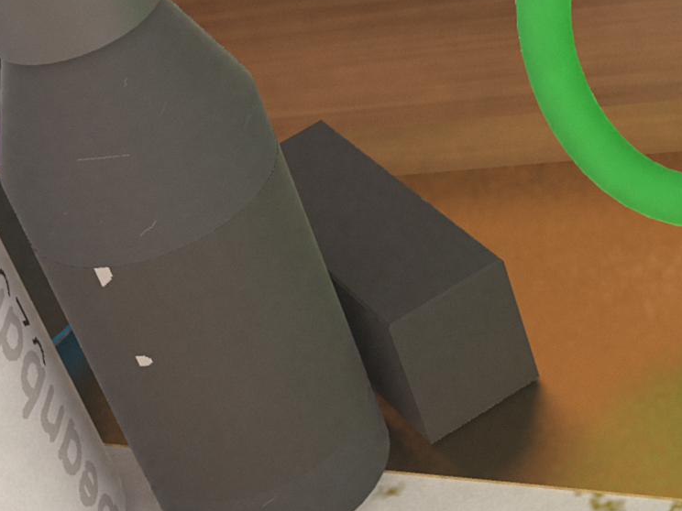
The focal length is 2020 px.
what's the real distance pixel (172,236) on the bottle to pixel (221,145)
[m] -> roughly 0.017m
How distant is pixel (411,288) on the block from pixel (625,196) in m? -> roughly 0.044m
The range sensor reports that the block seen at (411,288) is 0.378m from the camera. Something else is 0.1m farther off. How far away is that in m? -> 0.478m
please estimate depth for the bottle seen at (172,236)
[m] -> roughly 0.335m
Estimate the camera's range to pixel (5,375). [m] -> roughly 0.351m
